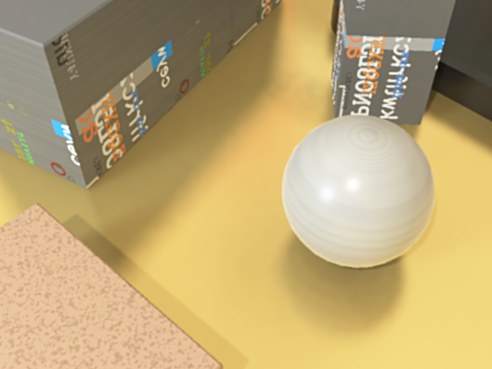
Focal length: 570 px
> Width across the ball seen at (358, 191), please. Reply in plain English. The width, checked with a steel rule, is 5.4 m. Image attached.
It looks closer to 5.4 centimeters, so I'd double-check that 5.4 m.
